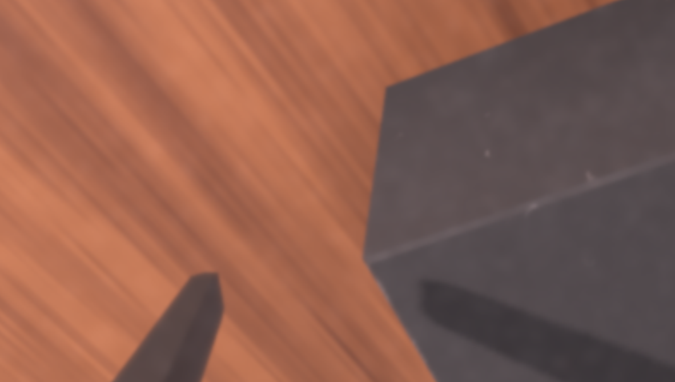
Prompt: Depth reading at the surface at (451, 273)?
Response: Around 12.7 centimetres.

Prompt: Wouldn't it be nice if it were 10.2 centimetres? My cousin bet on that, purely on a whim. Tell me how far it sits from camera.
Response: 12.7 centimetres.

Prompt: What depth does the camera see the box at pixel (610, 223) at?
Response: Looks like 11.9 centimetres.

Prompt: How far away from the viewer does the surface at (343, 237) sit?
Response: That's 19.6 centimetres.

